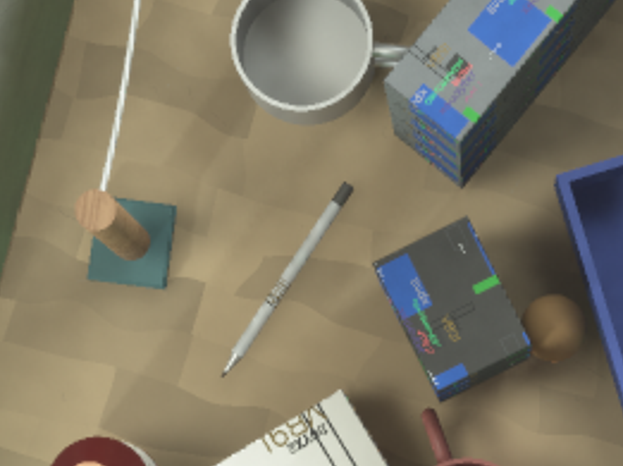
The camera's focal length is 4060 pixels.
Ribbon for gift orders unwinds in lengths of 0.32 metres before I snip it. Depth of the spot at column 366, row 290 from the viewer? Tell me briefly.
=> 2.62 metres.
